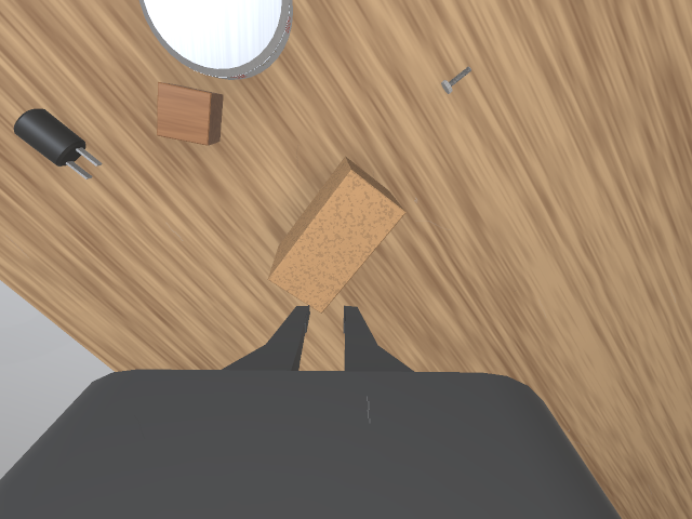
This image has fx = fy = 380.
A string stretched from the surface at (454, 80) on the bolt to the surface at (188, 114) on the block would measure 17.9 centimeters.
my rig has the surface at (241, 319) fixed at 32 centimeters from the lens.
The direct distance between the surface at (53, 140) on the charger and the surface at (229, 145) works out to 10.7 centimeters.
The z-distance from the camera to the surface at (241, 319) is 32 centimeters.
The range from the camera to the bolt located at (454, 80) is 25.3 centimeters.
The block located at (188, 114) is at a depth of 22.9 centimeters.
